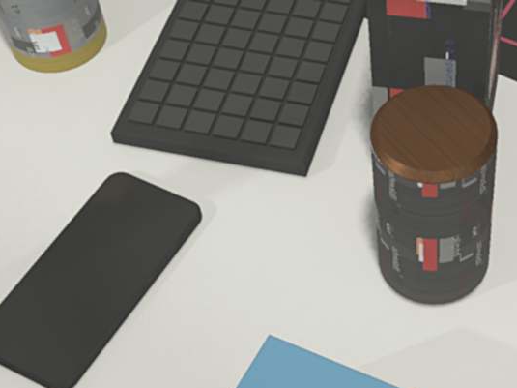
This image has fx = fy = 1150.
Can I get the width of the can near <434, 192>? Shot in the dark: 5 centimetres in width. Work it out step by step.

Depth ≈ 60.7 cm
Opposite edges: (374, 194), (493, 194)
Size in pixels = 493 − 374 = 119 px
Real size = depth × size in pixels / focal length = 60.7 × 119 / 1150 = 6.3 cm
